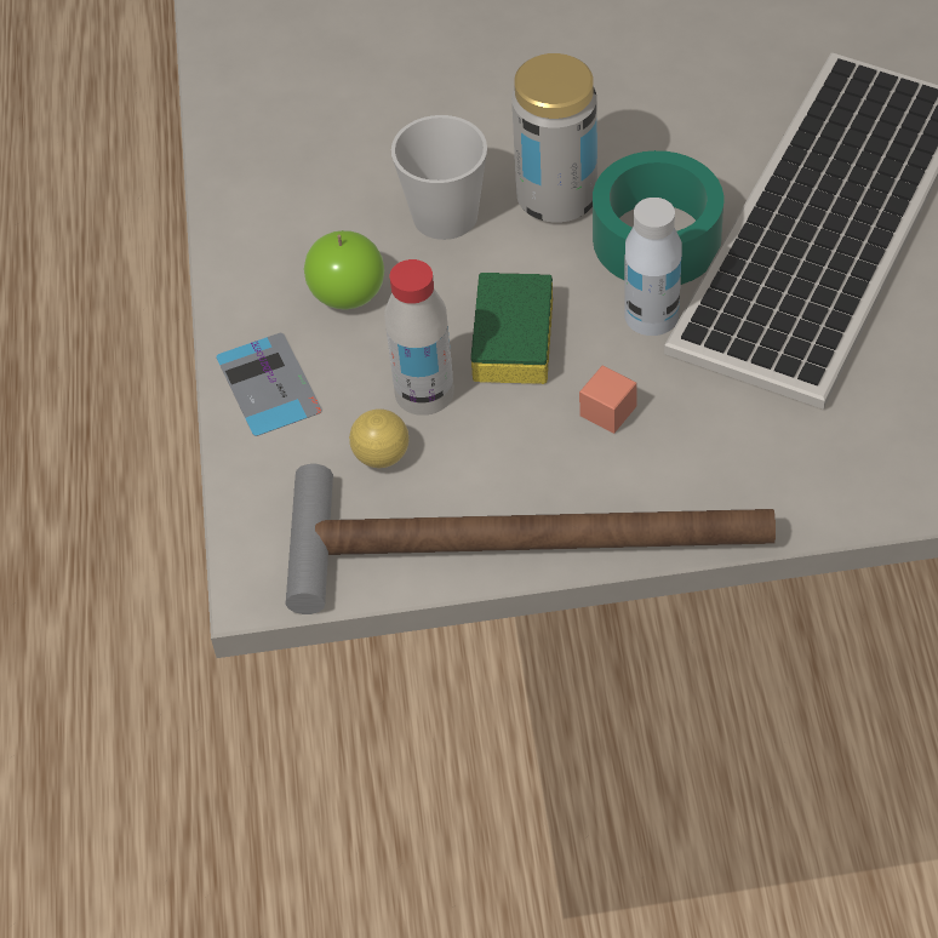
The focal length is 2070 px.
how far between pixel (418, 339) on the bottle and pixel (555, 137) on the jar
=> Around 0.21m
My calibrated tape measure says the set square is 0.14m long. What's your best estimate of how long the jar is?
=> Around 0.13m
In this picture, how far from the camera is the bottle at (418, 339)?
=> Around 1.47m
